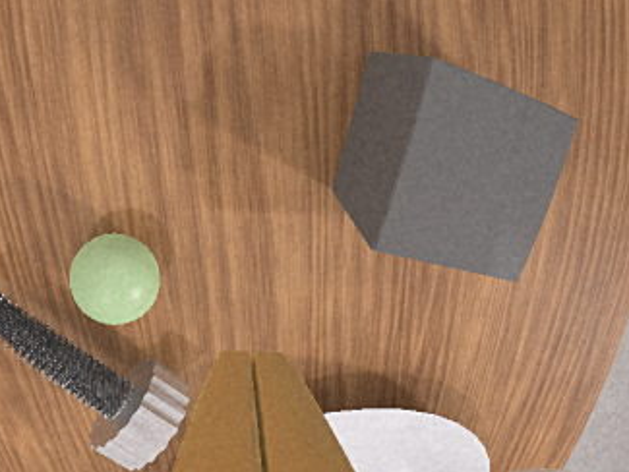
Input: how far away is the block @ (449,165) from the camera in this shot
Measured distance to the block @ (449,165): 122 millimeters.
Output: 122 millimeters.
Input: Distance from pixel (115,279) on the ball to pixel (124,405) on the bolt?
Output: Straight line: 58 millimeters.
